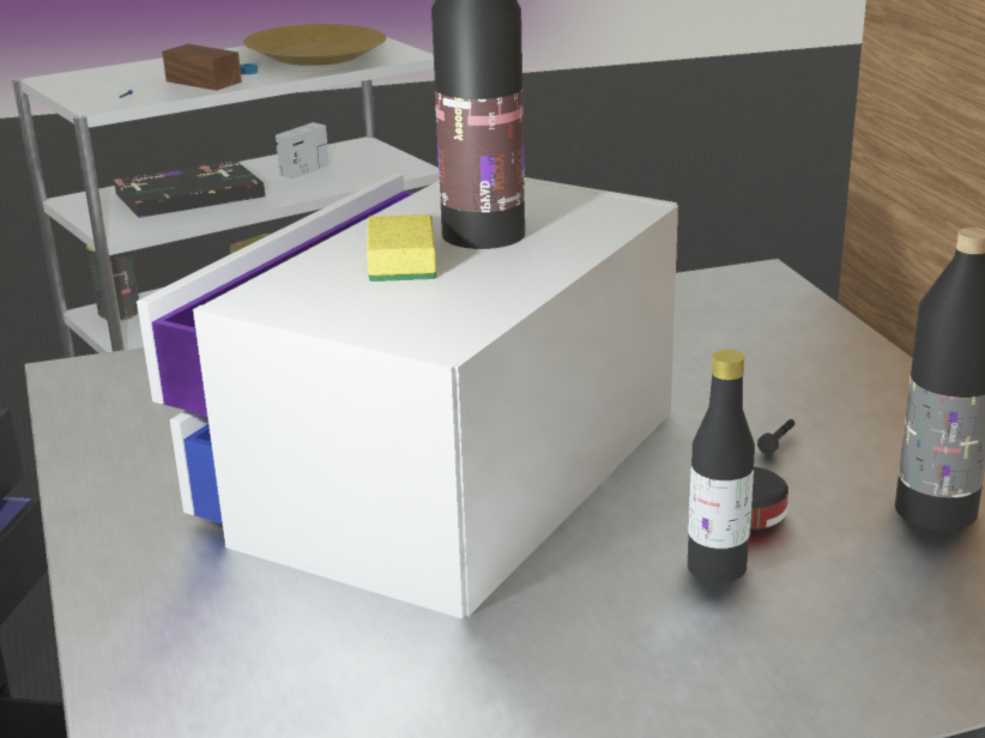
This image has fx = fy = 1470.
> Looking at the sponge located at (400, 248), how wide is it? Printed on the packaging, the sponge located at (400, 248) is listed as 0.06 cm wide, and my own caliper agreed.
0.06 cm can't be right. It looks like about 0.06 m.
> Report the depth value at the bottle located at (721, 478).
1.38 m
